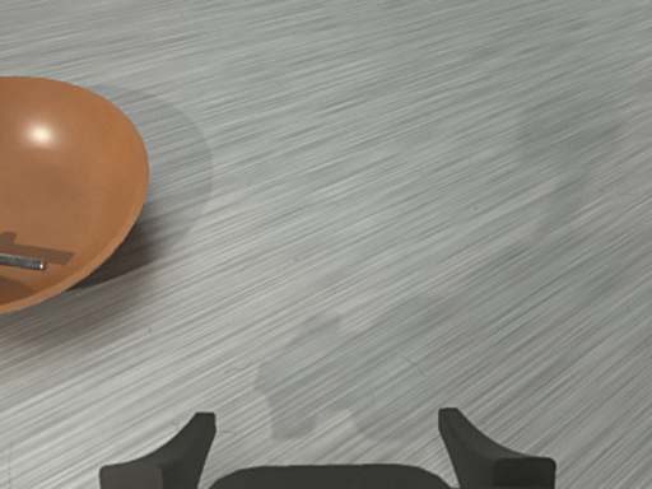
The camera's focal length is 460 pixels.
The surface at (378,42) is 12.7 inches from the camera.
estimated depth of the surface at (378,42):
12.7 inches
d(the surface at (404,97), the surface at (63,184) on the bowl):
8.1 inches
